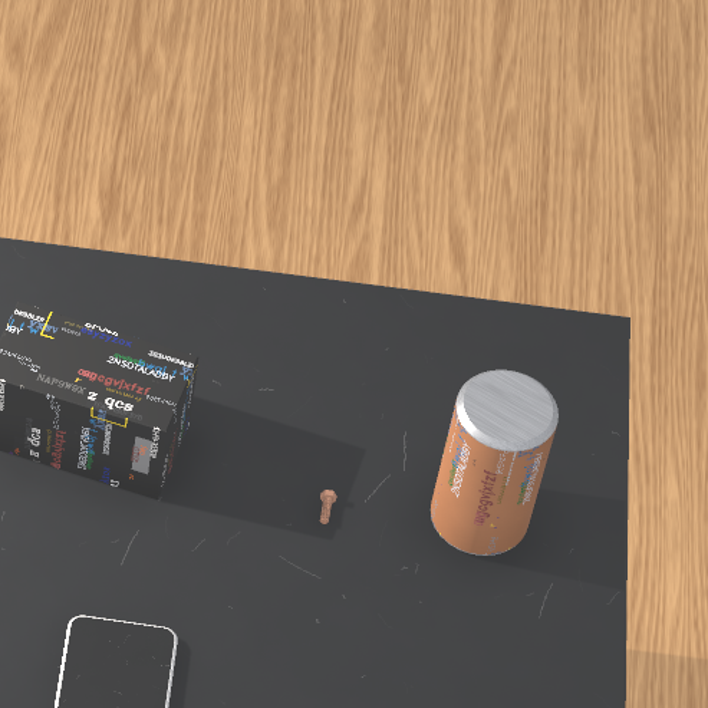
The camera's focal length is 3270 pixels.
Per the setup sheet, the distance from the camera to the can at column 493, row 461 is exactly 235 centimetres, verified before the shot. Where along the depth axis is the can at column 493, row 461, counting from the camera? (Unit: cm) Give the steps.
Depth = 235.0 cm, as given
There's nothing to calculate: the depth is 235.0 cm.
